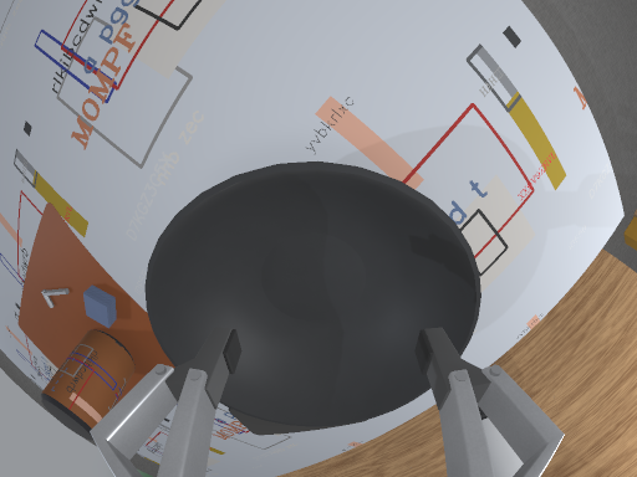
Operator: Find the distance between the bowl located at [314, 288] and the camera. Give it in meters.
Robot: approx. 0.201 metres
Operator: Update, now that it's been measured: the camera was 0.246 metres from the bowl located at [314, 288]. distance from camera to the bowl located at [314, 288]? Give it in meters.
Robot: 0.246 metres
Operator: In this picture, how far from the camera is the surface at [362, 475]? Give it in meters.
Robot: approx. 0.514 metres
